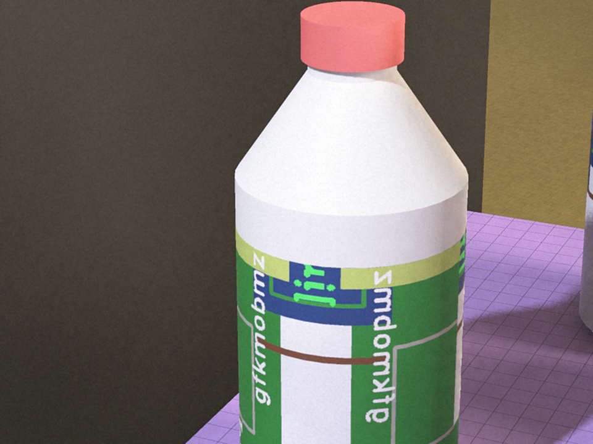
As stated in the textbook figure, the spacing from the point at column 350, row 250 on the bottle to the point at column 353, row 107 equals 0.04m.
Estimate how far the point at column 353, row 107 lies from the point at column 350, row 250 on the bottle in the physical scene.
According to the information above, 0.04m.
